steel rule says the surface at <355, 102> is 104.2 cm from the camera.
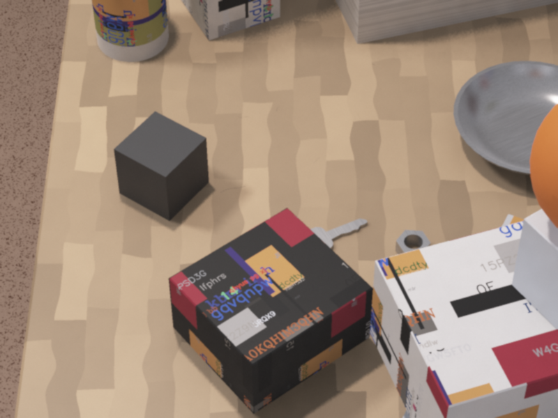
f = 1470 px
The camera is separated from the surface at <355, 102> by 104.2 cm.
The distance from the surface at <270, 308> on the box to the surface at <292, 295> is 1.6 cm.
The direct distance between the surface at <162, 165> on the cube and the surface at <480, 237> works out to 24.1 cm.
